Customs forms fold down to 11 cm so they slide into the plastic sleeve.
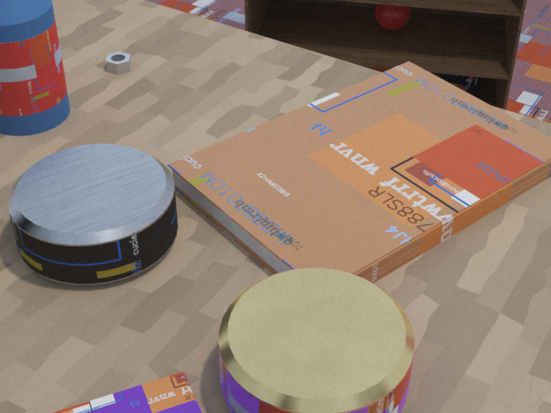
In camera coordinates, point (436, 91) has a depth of 56.6 cm.
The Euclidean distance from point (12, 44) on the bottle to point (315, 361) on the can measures 28 cm.
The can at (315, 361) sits 35.7 cm from the camera.
